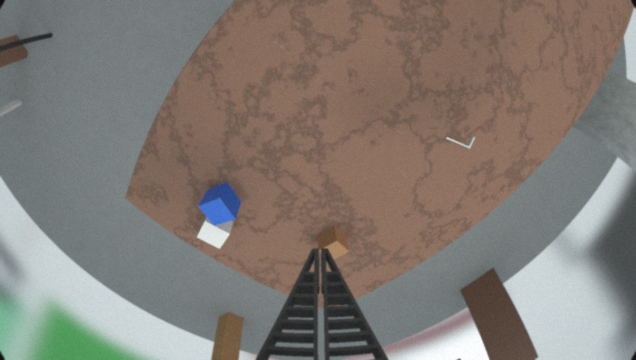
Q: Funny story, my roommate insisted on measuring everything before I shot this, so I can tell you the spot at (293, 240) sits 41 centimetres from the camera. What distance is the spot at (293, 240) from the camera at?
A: 41 centimetres.
